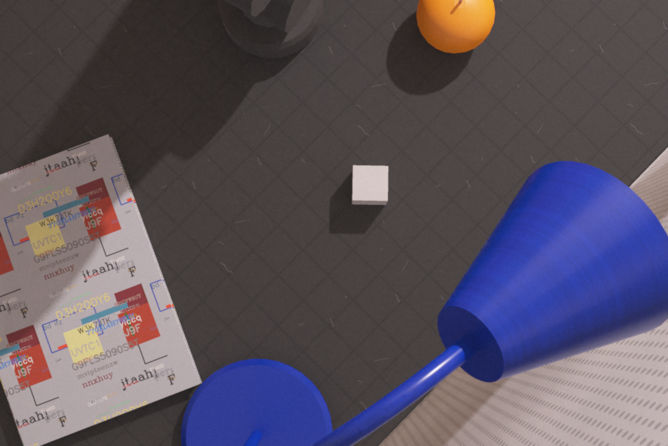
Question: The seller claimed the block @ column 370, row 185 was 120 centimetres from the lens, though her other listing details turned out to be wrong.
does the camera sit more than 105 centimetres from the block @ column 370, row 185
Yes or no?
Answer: No.

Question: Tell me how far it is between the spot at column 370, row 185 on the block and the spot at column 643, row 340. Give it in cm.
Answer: 26.3 centimetres.

